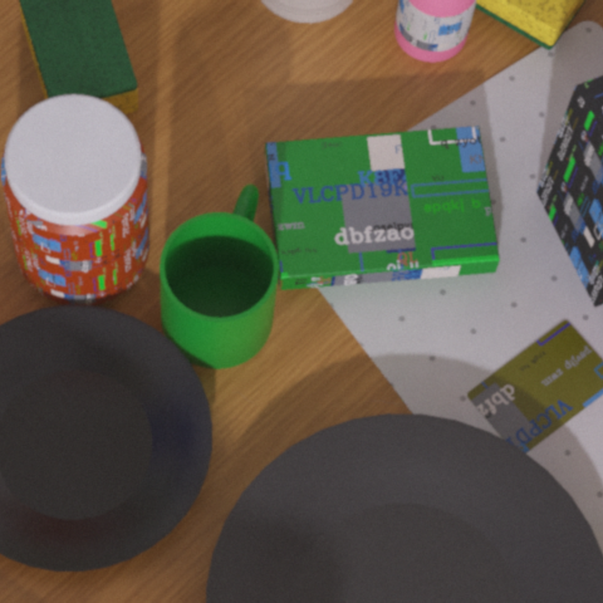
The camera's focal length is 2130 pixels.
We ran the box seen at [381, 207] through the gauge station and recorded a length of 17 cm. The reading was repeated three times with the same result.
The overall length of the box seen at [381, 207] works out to 17 cm.
